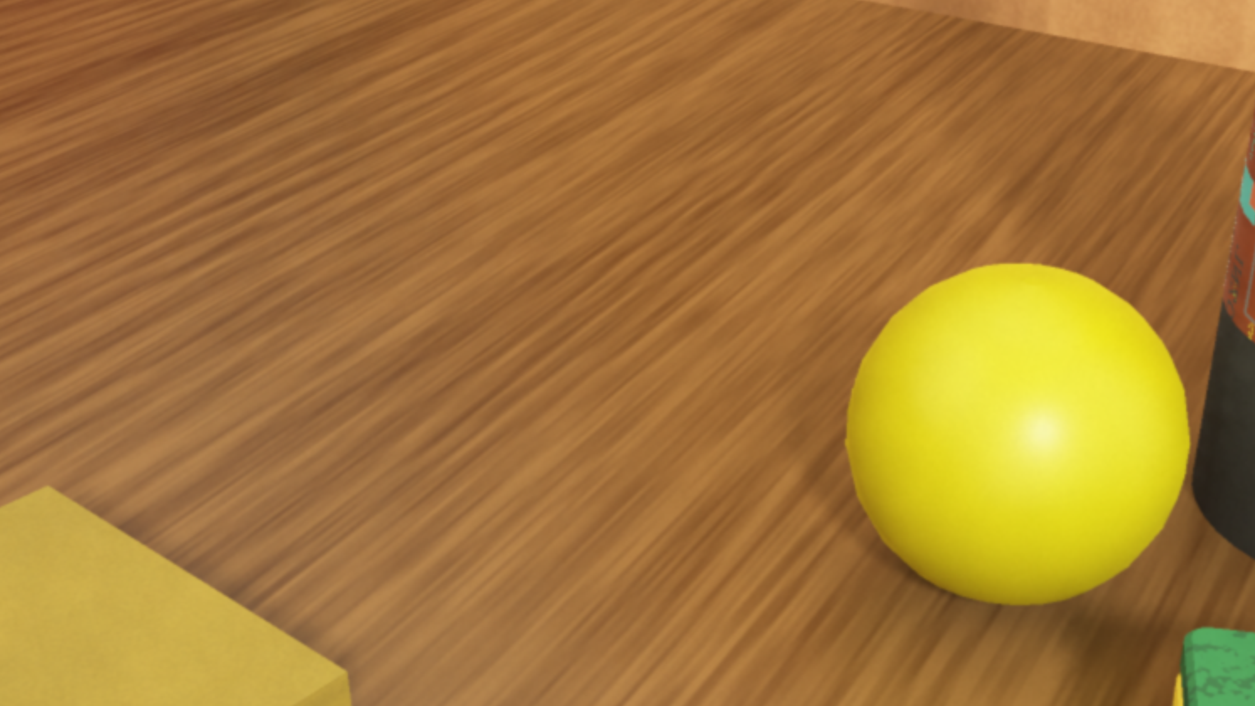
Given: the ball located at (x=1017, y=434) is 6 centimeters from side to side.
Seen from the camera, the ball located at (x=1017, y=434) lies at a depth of 29 centimeters.
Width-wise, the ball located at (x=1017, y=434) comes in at 6 centimeters.
